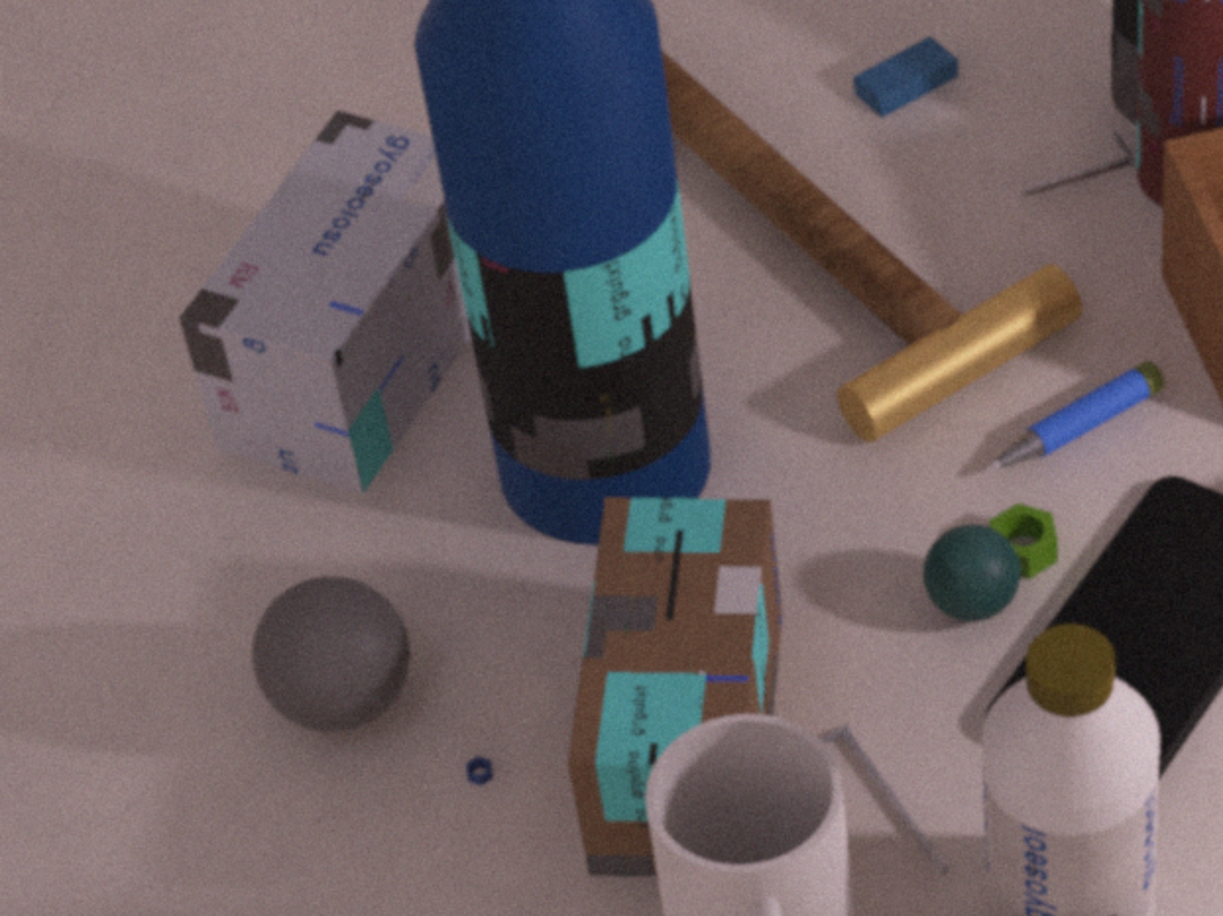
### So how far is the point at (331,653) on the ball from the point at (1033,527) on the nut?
around 0.29 metres

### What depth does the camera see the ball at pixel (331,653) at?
around 1.28 metres

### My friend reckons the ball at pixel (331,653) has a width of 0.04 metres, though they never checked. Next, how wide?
around 0.06 metres

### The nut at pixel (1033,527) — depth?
around 1.37 metres

